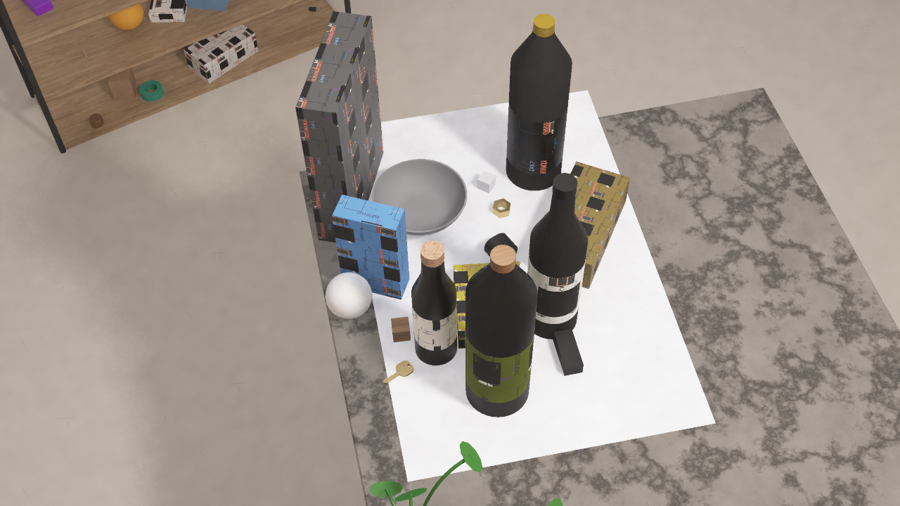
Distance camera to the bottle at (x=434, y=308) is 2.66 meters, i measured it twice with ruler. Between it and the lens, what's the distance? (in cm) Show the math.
Depth = 266.0 cm (from the question)
So the depth is 266.0 cm.
